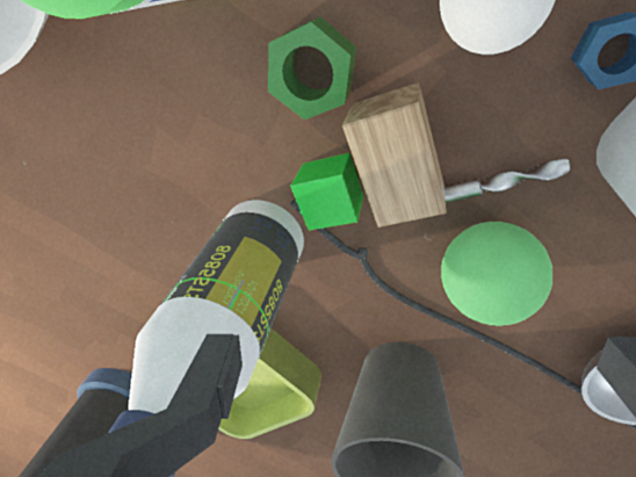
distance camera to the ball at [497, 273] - 0.196 m
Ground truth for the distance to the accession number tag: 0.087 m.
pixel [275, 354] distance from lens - 0.322 m
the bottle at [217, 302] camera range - 0.189 m
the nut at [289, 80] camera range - 0.201 m
